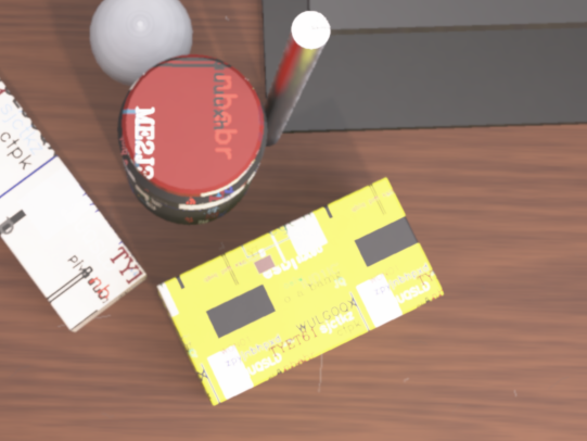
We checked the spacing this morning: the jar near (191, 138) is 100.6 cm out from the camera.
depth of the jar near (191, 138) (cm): 100.6
